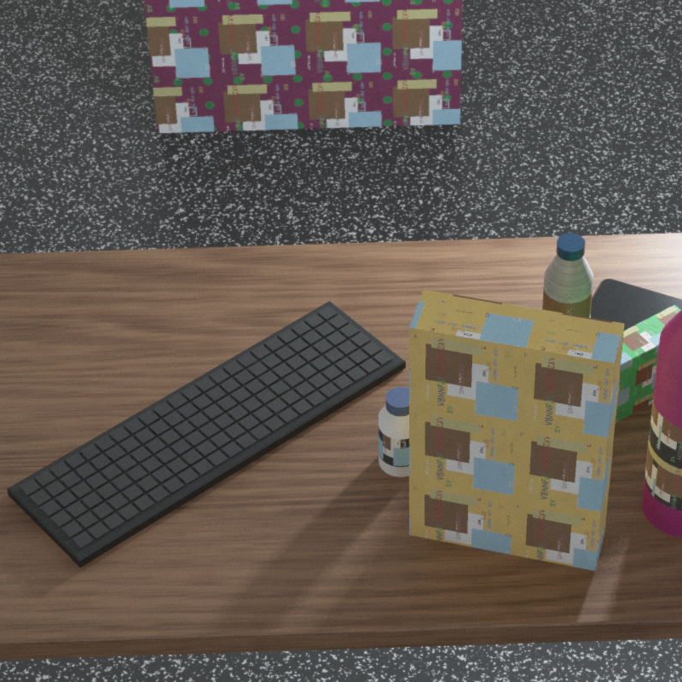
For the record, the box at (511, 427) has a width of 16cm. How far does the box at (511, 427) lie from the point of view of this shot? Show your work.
Physical size ≈ 16.0 cm (your figure)
Endpoints: (409, 420), (613, 440)
Apparent size = √((613 − 409)² + (440 − 420)²) = 205 px
Focal length ≈ 2190 px
Depth = focal length × physical size ÷ apparent size = 2190 × 16.0 ÷ 205 = 170.9 cm
